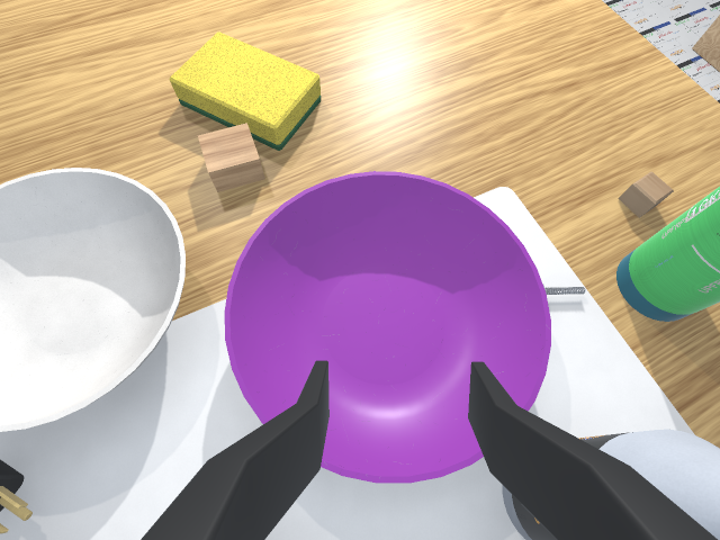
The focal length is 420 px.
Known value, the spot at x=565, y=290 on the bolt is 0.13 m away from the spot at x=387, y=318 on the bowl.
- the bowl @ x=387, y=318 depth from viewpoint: 0.296 m
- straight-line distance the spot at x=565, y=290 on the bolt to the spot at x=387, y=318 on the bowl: 0.13 m
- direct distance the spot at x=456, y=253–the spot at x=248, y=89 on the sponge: 0.217 m
